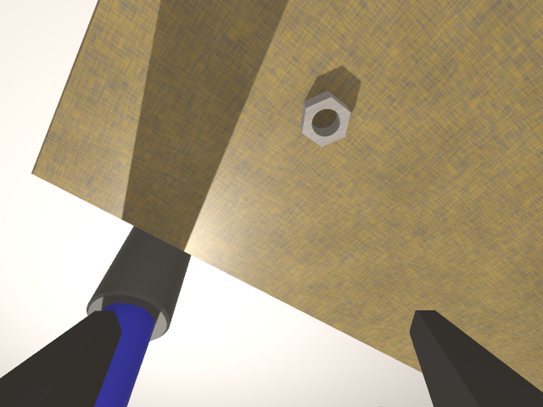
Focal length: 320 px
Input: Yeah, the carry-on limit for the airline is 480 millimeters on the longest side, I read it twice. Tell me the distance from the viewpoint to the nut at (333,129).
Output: Around 239 millimeters
